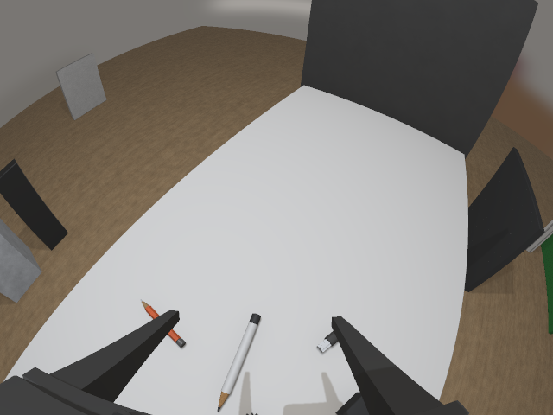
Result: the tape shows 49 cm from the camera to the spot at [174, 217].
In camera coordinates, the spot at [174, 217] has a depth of 49 cm.
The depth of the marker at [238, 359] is 32 cm.
